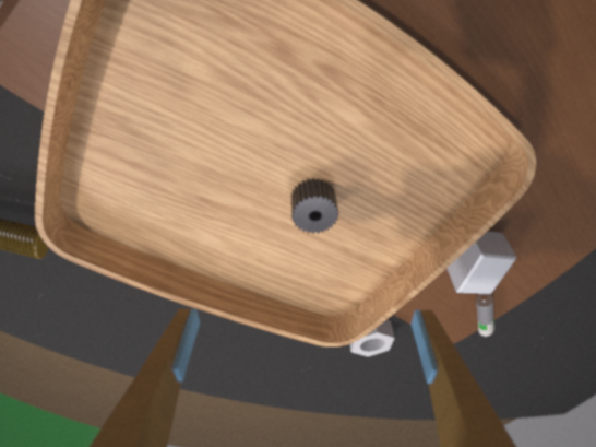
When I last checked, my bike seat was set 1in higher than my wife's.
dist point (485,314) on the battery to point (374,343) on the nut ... 4in
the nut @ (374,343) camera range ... 11in
